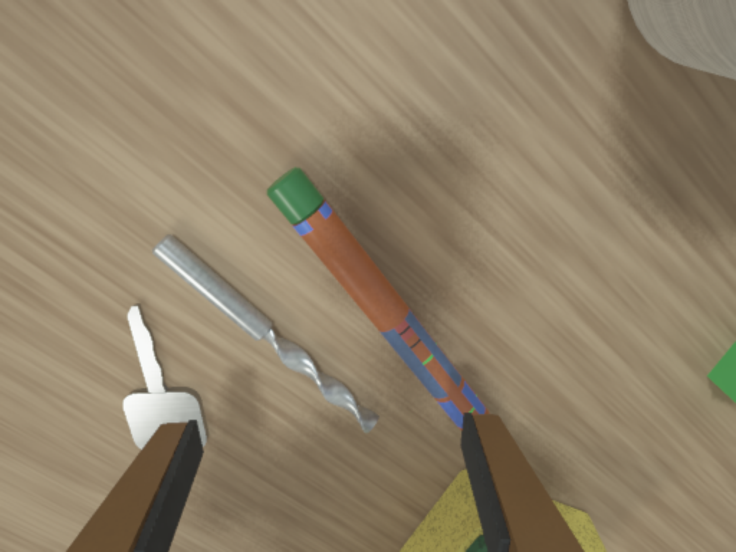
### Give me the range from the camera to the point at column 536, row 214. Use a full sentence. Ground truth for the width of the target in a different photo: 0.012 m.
The point at column 536, row 214 has a depth from the camera of 0.15 m.

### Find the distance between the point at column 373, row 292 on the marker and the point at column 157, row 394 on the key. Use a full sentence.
The direct distance between the point at column 373, row 292 on the marker and the point at column 157, row 394 on the key works out to 0.087 m.

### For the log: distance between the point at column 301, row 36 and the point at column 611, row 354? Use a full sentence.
Going straight from the point at column 301, row 36 to the point at column 611, row 354 covers 0.143 m.

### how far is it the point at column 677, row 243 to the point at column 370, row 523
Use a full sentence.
The point at column 677, row 243 and the point at column 370, row 523 are 0.157 m apart.

